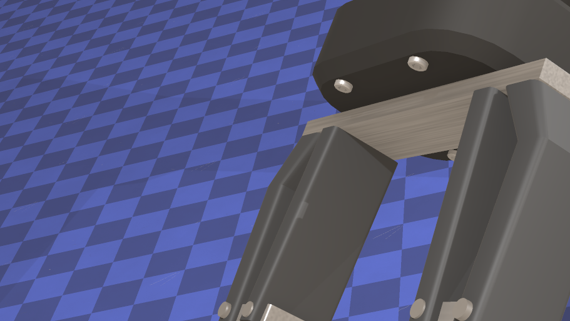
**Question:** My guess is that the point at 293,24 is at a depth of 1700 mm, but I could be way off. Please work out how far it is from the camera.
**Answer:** 1289 mm

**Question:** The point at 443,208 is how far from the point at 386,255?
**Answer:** 568 mm

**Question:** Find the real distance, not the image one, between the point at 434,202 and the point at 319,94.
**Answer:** 262 mm

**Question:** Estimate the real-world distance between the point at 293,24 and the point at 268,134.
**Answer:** 258 mm

